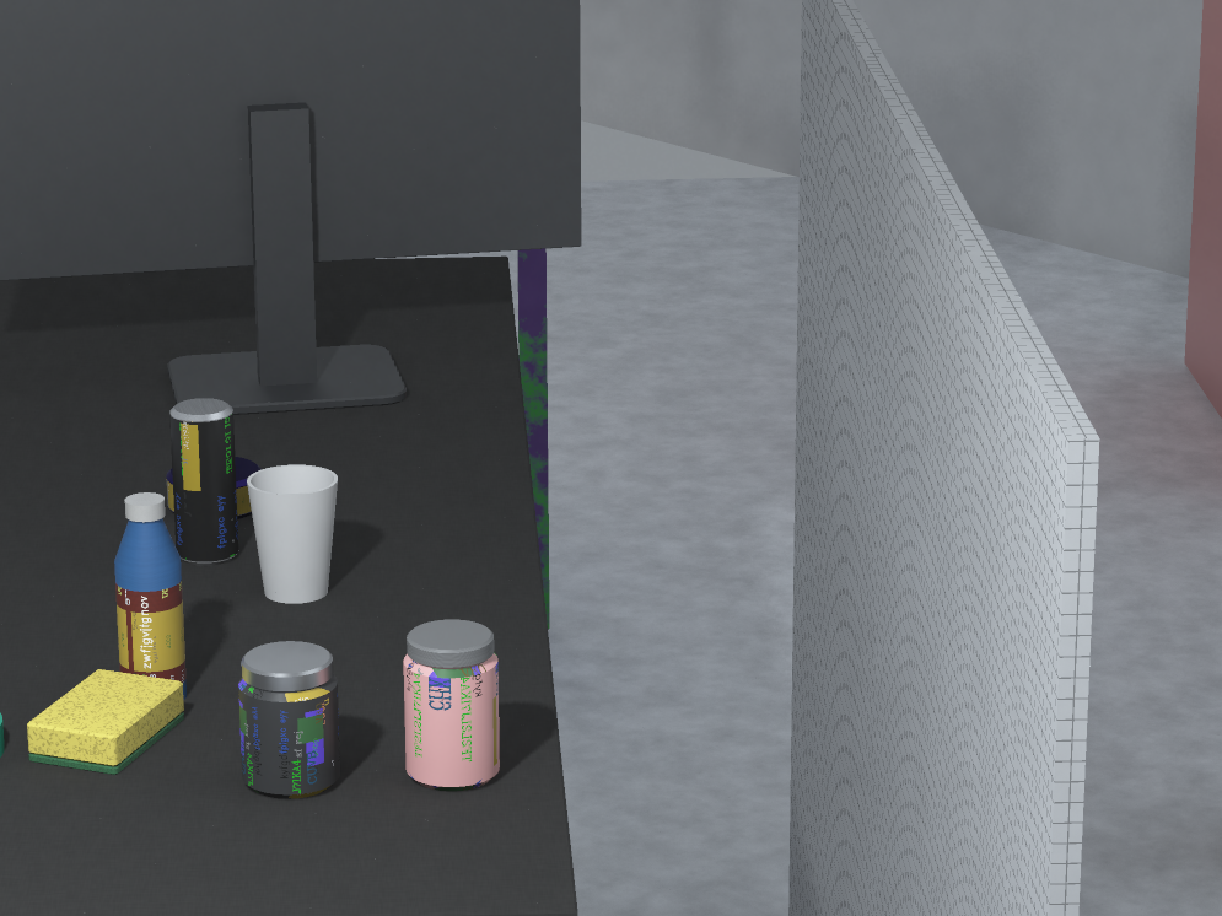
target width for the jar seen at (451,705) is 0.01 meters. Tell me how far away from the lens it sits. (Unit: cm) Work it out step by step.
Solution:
Real size ≈ 6.7 cm
Edge pixels: (404, 705), (497, 704)
Size in pixels = √((497 − 404)² + (705 − 704)²) = 93 px
Focal length ≈ 3680 px
Distance from the camera = focal length × real size / size in pixels = 3680 × 6.7 / 93 = 265.1 cm
